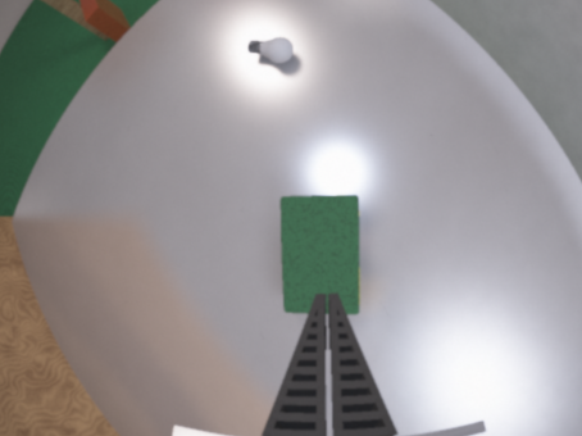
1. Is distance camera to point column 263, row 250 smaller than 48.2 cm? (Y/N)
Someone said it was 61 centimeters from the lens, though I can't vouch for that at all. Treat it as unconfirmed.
Y.
